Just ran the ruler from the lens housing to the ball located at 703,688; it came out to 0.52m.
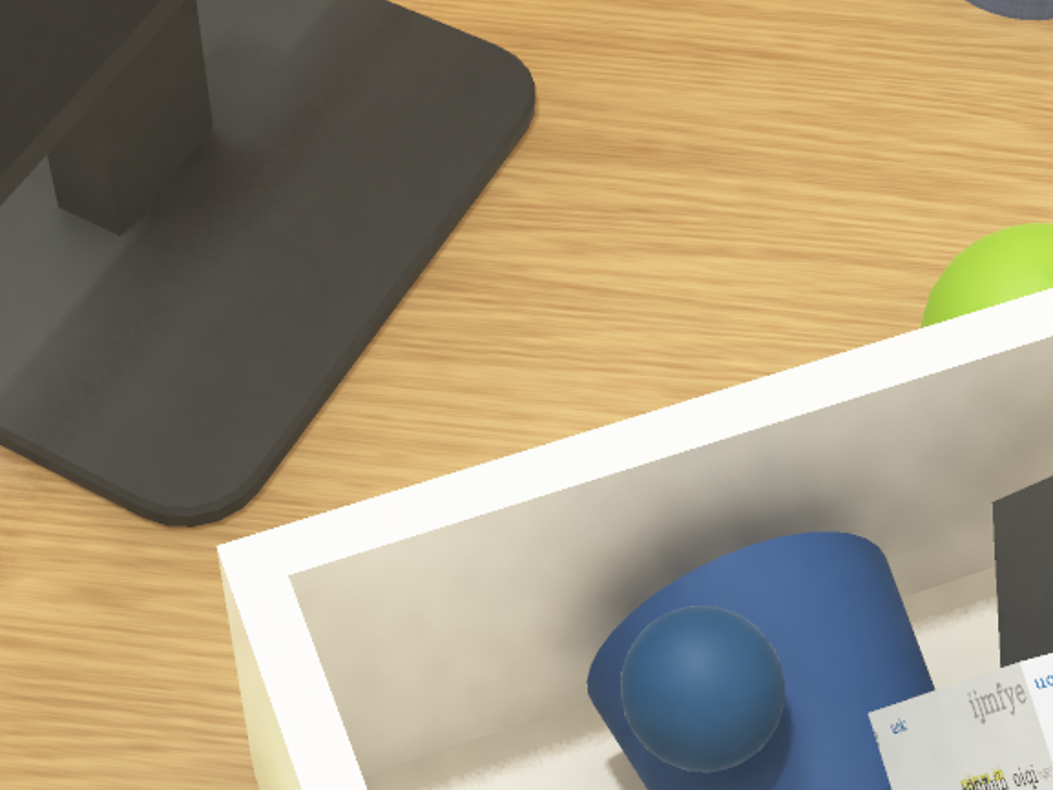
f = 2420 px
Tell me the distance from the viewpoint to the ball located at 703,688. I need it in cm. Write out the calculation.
Distance from the camera: about 52.0 cm, as given
There's nothing to calculate: the depth is 52.0 cm.
